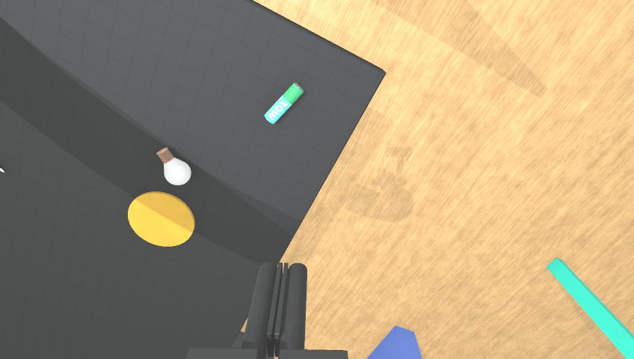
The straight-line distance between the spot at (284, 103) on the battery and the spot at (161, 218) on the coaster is 0.231 m.
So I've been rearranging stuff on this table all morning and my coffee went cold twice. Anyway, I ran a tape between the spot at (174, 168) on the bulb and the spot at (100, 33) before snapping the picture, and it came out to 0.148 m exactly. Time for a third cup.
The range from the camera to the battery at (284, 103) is 0.351 m.
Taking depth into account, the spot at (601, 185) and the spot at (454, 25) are 0.928 m apart.
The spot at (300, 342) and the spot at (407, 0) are 1.192 m apart.
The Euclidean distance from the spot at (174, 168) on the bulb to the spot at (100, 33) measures 0.148 m.
